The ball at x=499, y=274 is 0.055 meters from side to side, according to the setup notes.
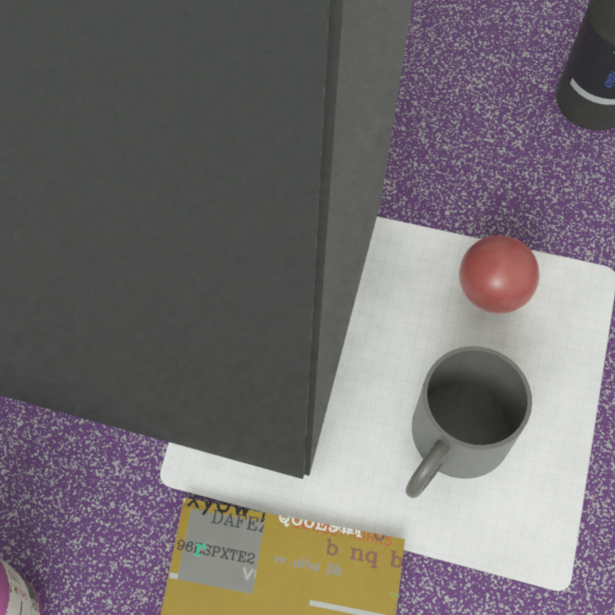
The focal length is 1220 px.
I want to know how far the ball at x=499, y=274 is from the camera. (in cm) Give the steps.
Physical size = 5.5 cm (as stated)
Edge pixels: (458, 274), (539, 274)
Apparent size = 539 - 458 = 81 px
Depth = focal length * physical size / apparent size = 1220 * 5.5 / 81 = 82.8 cm
